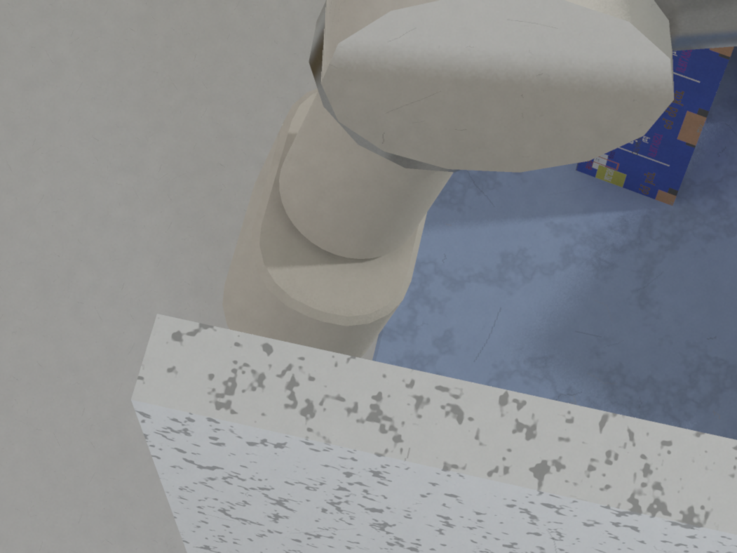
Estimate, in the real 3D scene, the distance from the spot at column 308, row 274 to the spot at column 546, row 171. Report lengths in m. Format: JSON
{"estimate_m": 0.363}
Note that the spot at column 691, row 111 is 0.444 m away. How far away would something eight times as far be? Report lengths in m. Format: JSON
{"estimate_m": 3.552}
